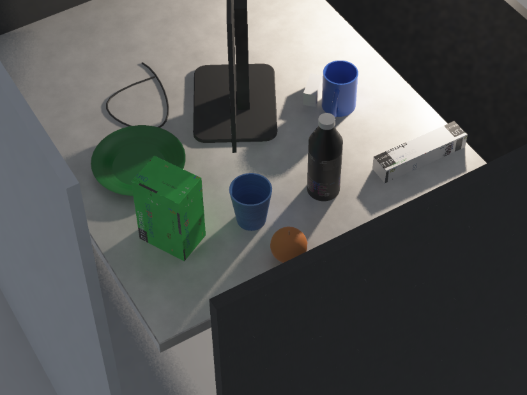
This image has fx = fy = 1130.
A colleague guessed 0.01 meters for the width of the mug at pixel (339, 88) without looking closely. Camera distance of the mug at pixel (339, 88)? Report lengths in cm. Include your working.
Real span ≈ 6.9 cm
Opposite edges: (322, 87), (356, 89)
Apparent span = √((356 − 322)² + (89 − 87)²) = 34 px
Distance = focal length × real span / apparent span = 1130 × 6.9 / 34 = 229.3 cm
